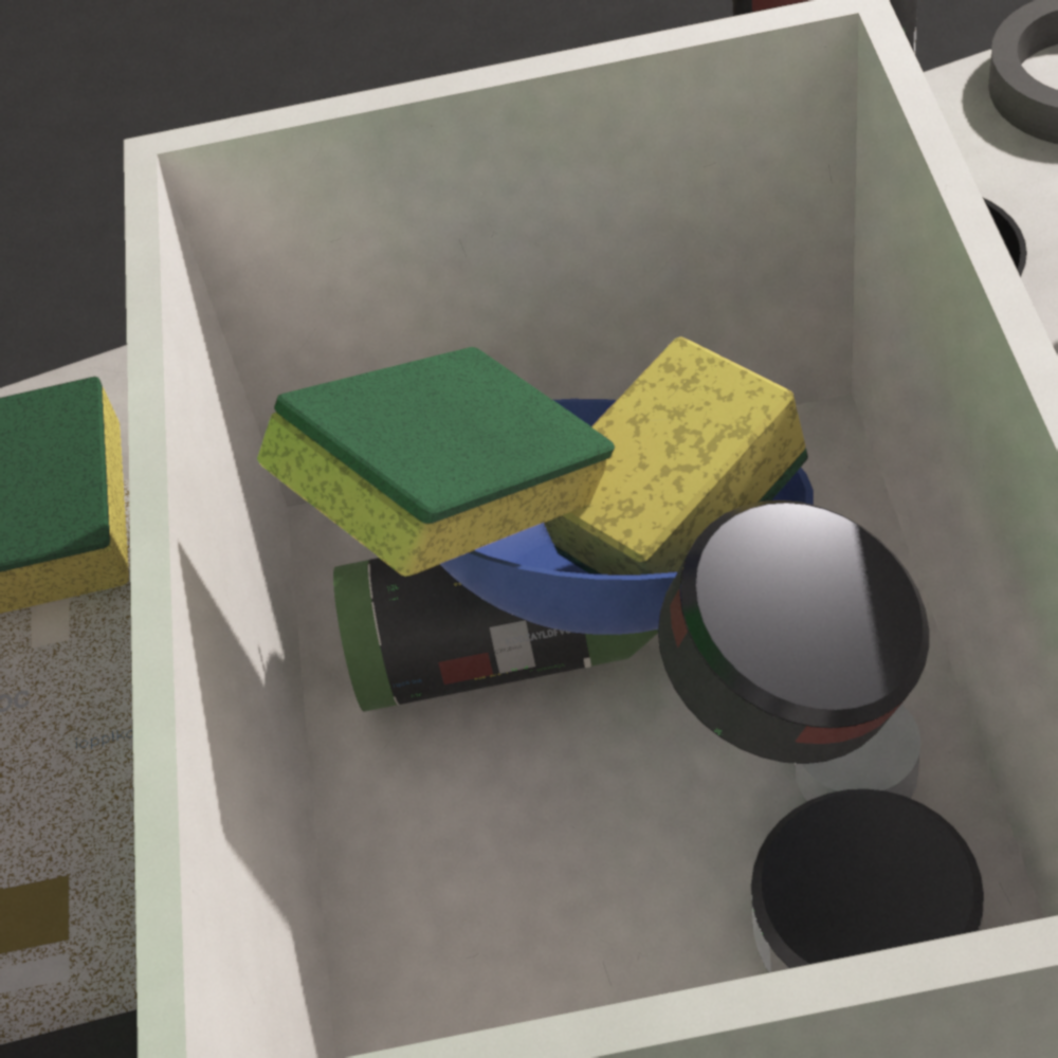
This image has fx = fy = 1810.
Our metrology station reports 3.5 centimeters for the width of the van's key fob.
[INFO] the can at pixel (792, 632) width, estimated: 8.3 centimeters
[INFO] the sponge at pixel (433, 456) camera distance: 58 centimeters
